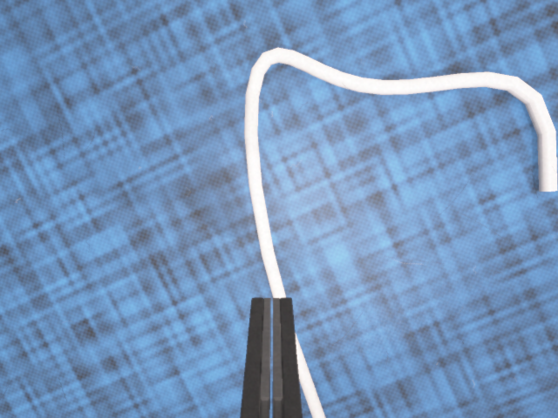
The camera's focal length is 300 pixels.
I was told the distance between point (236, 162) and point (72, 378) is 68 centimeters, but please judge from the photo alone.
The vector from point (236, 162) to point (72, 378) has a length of 15.2 centimeters.
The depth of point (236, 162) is 15.2 centimeters.
